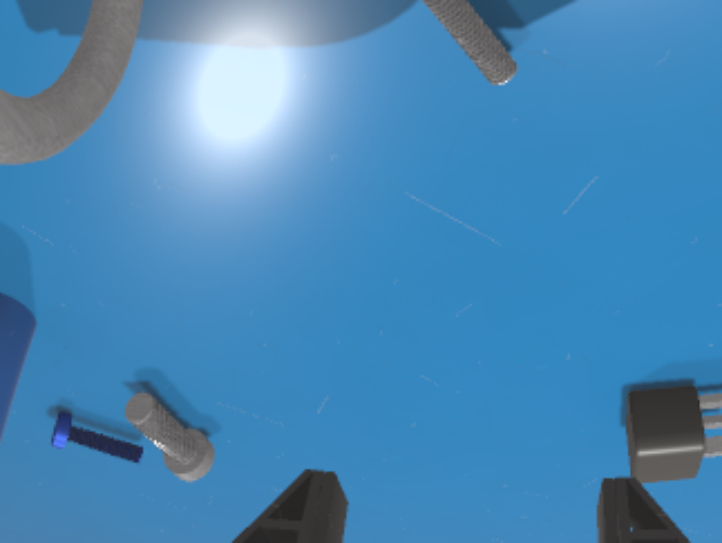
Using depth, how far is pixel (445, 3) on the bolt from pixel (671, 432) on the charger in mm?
Close to 205 mm.
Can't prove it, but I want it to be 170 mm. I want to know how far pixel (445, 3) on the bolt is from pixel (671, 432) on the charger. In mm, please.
It comes to 205 mm.
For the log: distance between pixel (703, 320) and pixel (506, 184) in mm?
I'd say 104 mm.
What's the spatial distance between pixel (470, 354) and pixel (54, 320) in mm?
172 mm
